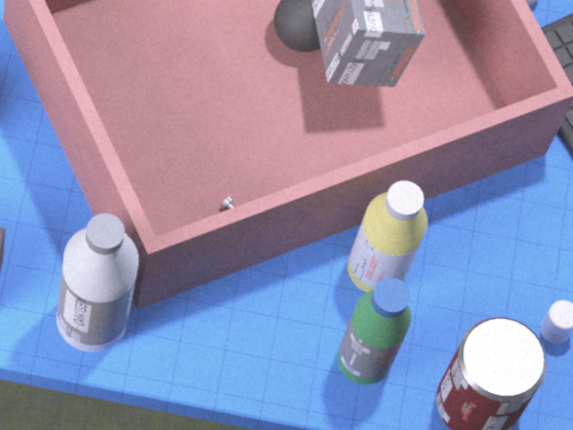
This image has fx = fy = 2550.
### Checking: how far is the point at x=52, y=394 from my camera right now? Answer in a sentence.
The camera is 3.04 m from the point at x=52, y=394.

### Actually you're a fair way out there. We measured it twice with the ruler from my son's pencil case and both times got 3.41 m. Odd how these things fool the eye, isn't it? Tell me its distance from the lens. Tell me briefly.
3.41 m.

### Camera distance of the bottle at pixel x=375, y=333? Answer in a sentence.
It's 2.33 m away.

